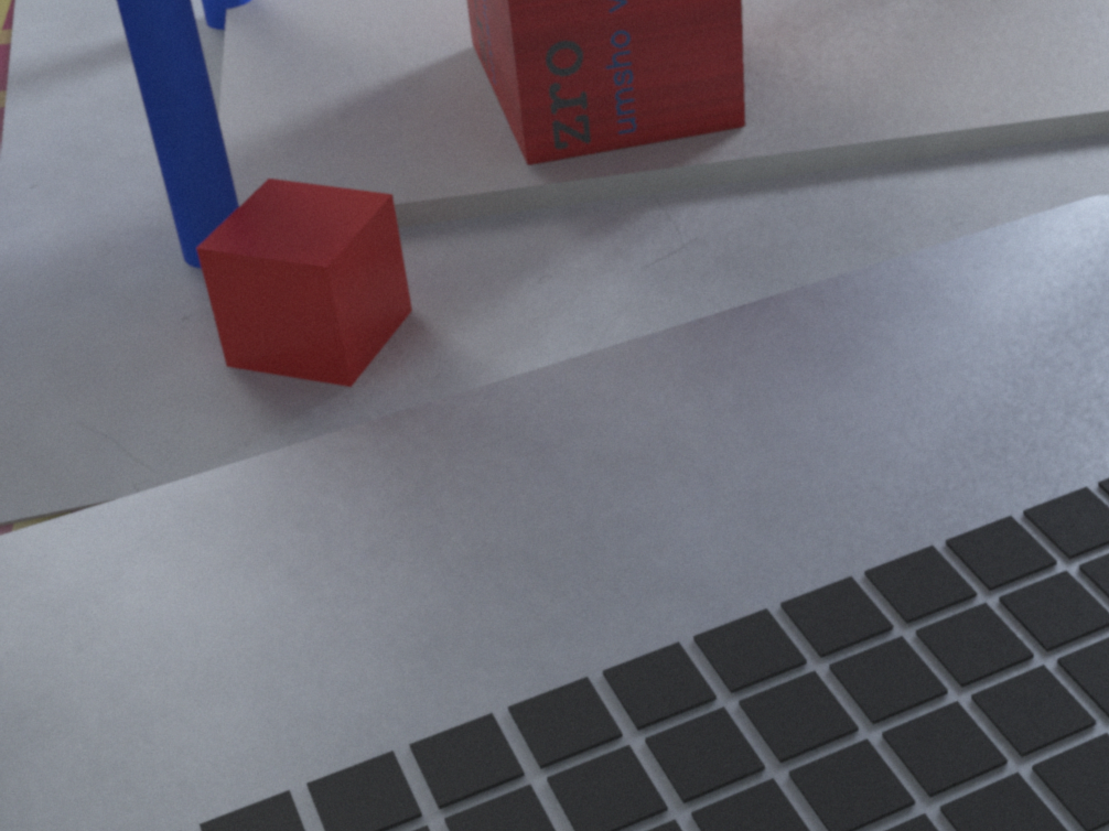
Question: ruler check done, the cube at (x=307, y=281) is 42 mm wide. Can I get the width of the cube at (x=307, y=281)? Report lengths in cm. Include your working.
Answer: True span ≈ 4.2 cm (your figure)
There's nothing to calculate: the width is 4.2 cm.
